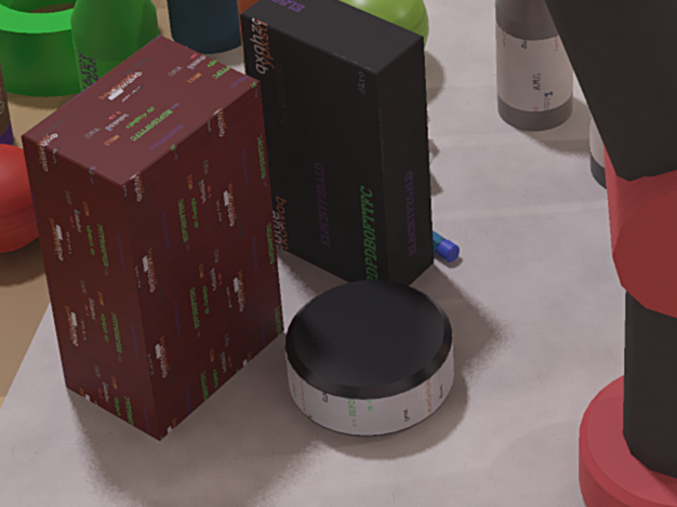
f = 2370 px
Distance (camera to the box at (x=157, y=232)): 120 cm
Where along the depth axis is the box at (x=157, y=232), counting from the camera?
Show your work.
Depth ~ 120.0 cm (your figure)
So the depth is 120.0 cm.
